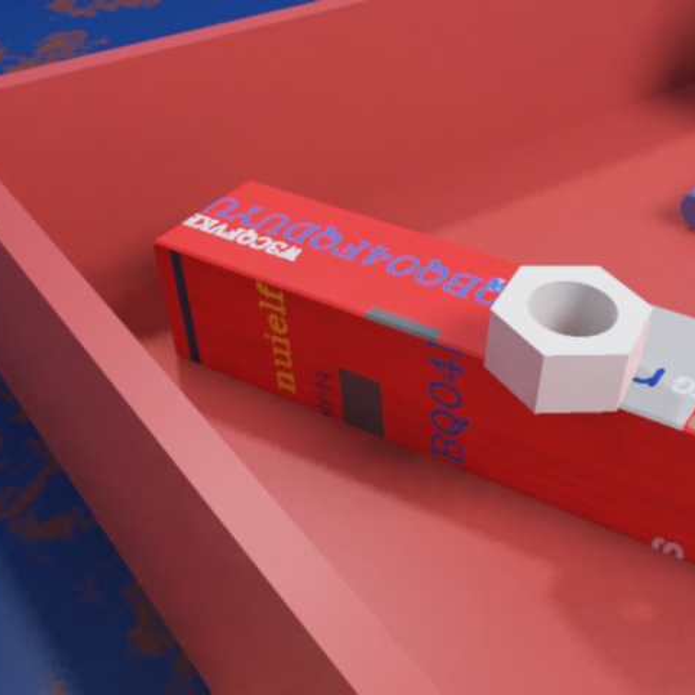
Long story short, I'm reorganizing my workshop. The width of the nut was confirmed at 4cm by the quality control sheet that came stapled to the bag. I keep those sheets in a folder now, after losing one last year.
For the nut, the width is 4cm.
